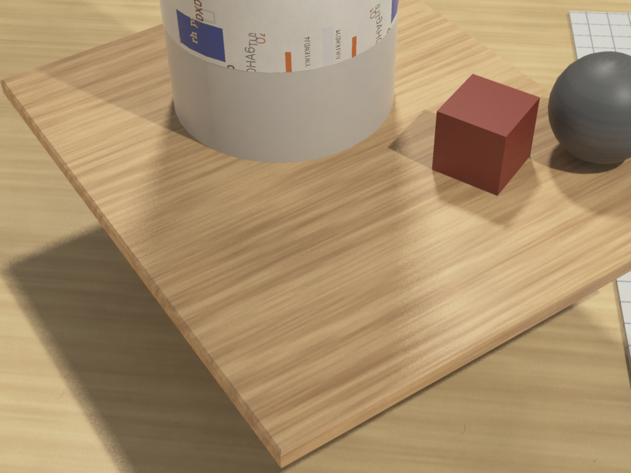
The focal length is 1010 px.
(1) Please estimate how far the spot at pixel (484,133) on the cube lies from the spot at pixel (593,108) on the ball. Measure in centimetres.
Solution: 3.8 centimeters
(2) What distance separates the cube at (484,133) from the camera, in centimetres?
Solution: 34.4 centimeters
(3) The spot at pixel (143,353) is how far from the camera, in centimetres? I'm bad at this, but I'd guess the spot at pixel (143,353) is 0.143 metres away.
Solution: 40 centimeters
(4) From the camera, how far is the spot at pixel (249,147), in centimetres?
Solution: 37 centimeters
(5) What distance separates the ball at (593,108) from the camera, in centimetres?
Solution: 34.4 centimeters
